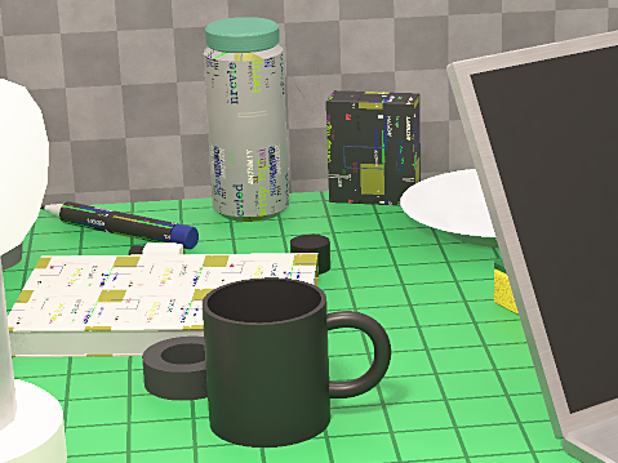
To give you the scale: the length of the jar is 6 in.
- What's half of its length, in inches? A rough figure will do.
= 3
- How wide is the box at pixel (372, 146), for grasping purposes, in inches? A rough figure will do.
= 3
